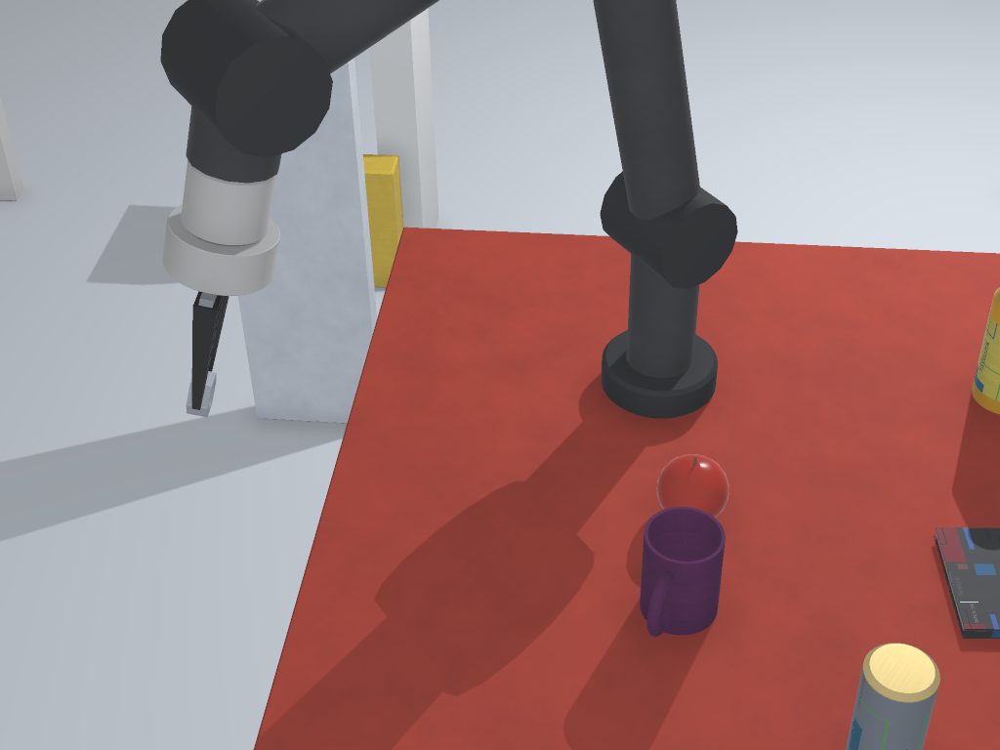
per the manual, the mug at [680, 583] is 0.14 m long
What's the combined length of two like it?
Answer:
It works out to 0.28 m.
